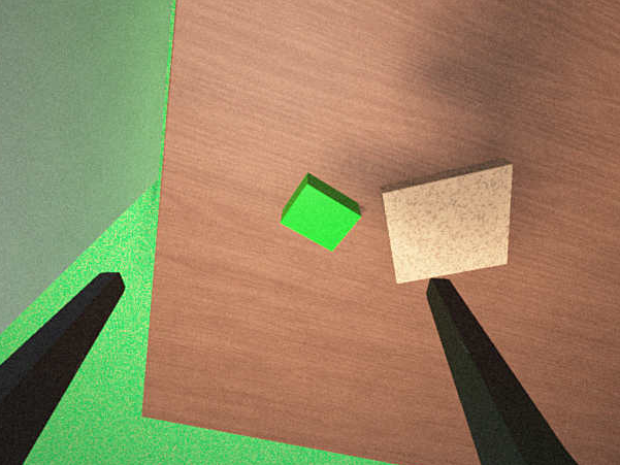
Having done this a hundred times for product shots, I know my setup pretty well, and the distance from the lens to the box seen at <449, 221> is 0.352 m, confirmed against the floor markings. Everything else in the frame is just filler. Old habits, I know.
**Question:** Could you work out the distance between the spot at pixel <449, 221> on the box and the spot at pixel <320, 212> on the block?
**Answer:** about 0.136 m

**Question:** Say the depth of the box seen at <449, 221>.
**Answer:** 0.352 m

